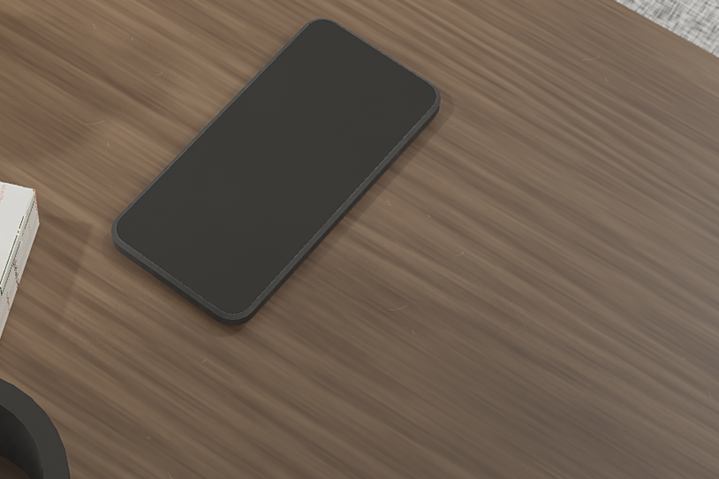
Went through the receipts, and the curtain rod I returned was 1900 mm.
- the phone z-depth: 878 mm
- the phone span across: 70 mm
